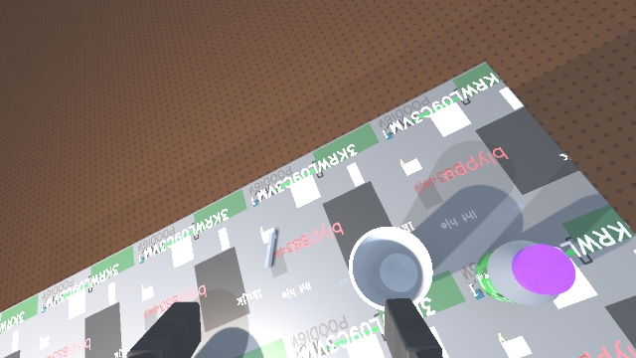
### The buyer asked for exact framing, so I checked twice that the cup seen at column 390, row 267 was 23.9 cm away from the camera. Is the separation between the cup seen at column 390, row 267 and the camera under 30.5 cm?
Yes.

